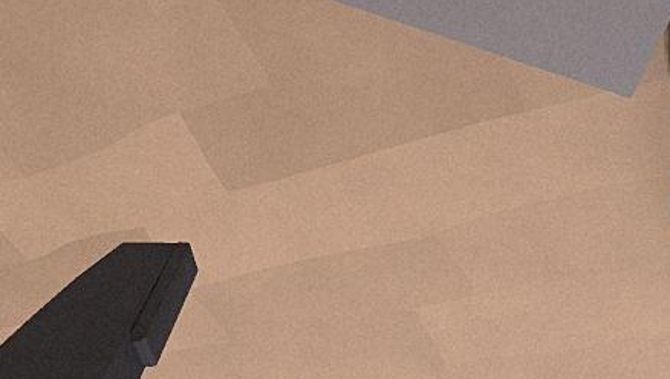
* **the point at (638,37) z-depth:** 16.3 cm
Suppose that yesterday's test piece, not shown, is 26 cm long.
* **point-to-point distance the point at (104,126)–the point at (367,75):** 12.2 cm
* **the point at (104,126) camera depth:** 29.4 cm
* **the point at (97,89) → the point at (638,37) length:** 21.4 cm
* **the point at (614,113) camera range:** 21.4 cm
